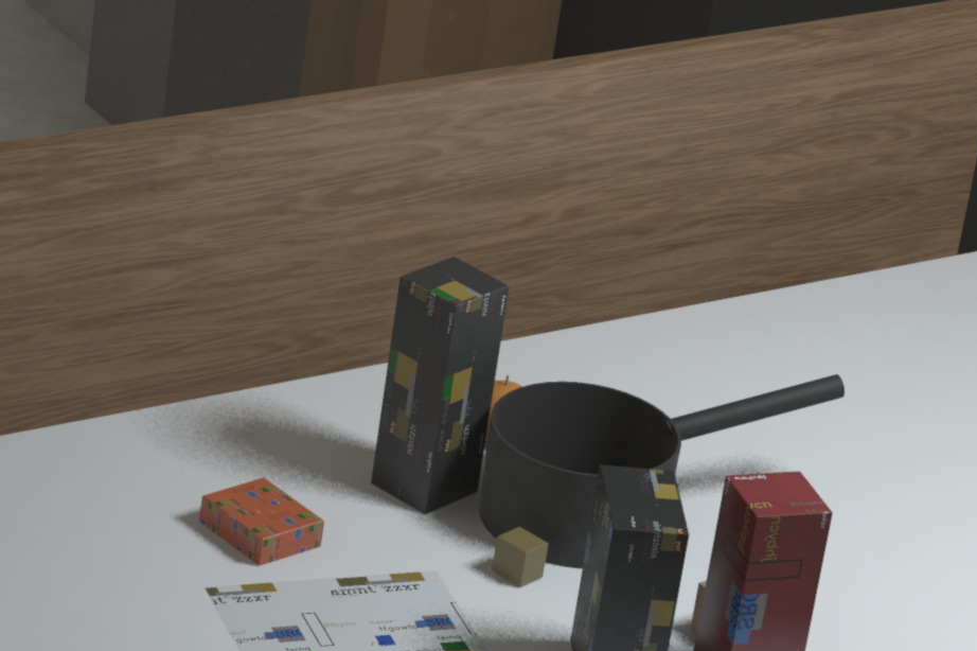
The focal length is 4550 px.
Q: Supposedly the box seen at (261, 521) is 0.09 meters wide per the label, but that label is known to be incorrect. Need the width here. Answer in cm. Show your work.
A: Depth: about 393.5 cm
Endpoints: (220, 491), (303, 551)
Size in the image = sqrt((303 - 220)^2 + (551 - 491)^2) = 102 px
Actual size = depth * size in the image / focal length = 393.5 * 102 / 4550 = 8.8 cm
